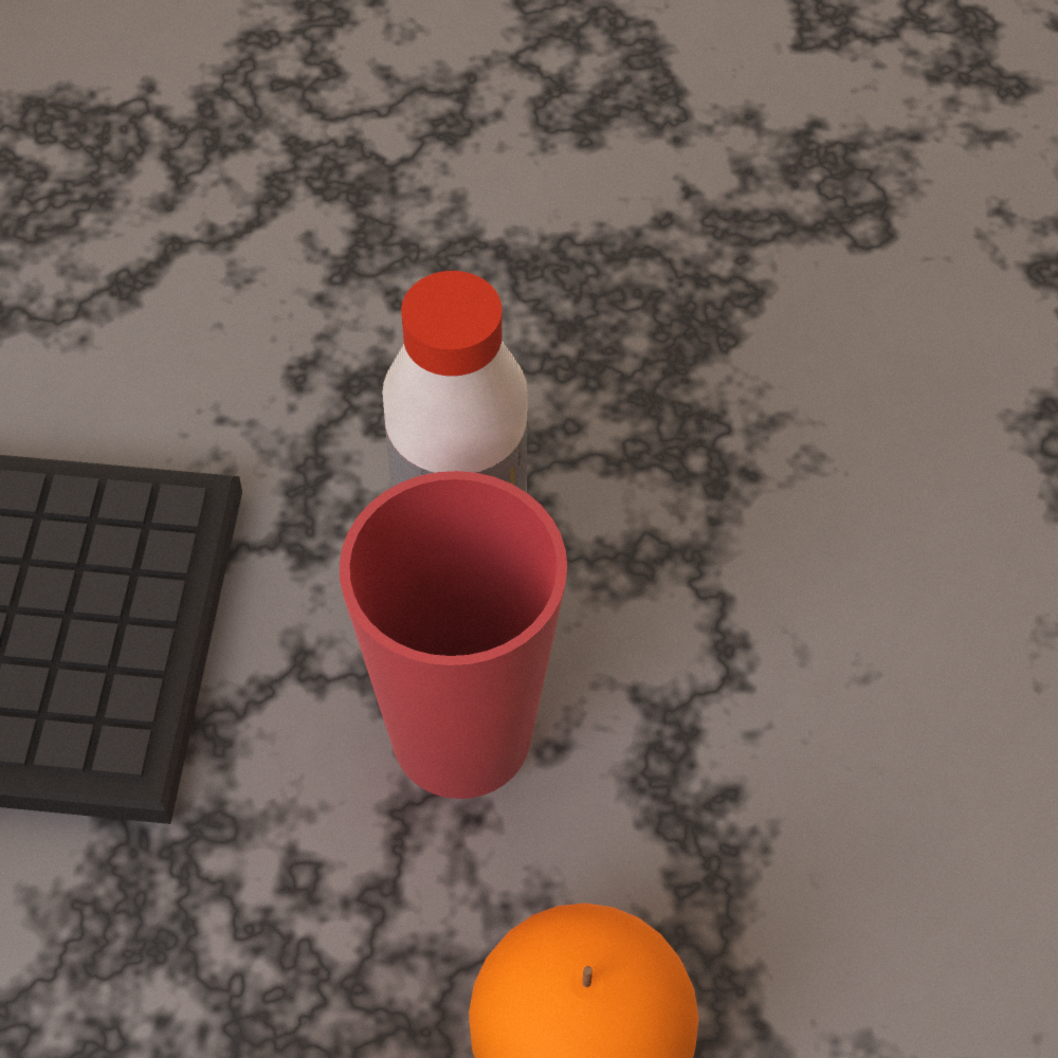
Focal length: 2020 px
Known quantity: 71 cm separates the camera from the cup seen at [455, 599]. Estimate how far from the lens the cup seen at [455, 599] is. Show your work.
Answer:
Depth = 71.0 cm (your figure)
Answer: 71.0 cm
